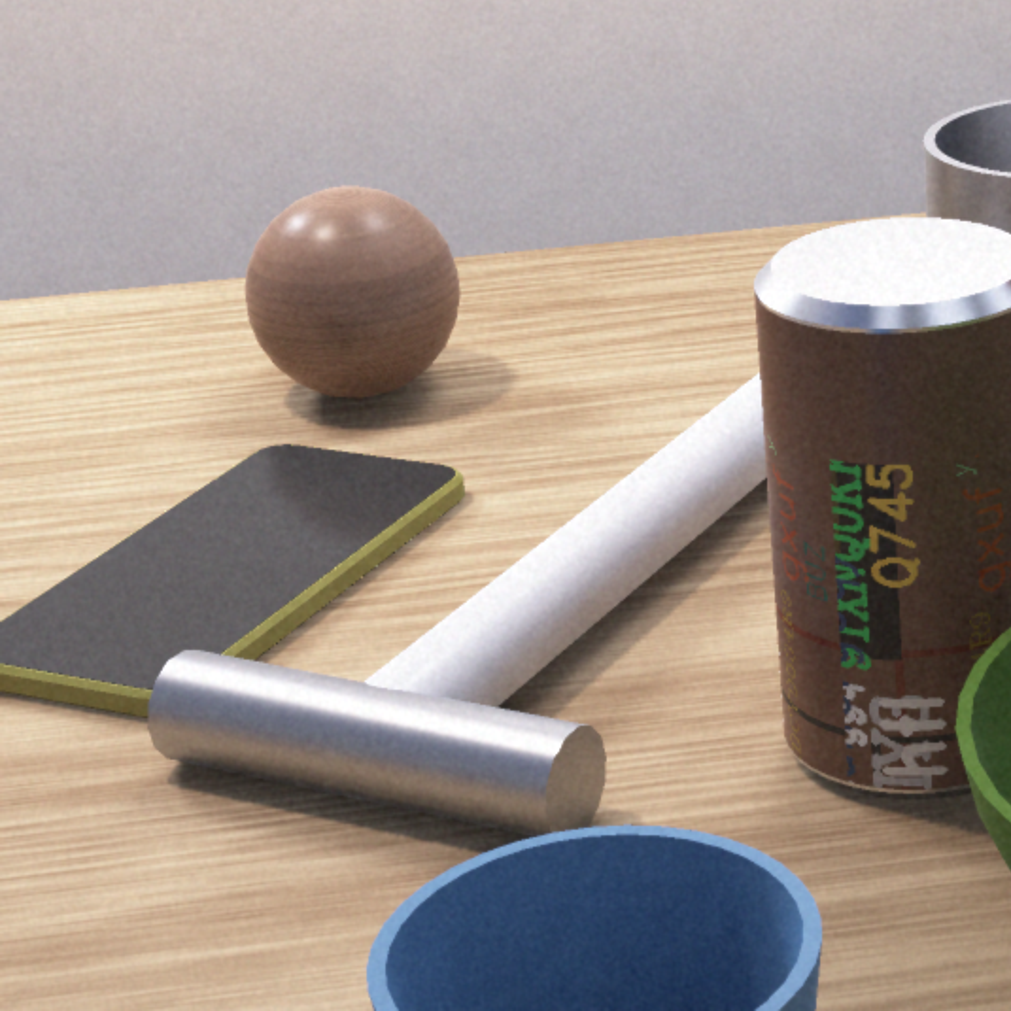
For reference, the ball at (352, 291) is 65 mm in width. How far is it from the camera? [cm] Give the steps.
True size ≈ 6.5 cm (given)
Opposite edges: (253, 331), (450, 253)
Size in pixels = √((450 − 253)² + (331 − 253)²) = 212 px
Focal length ≈ 2800 px
Depth = focal length × true size ÷ size in pixels = 2800 × 6.5 ÷ 212 = 85.8 cm
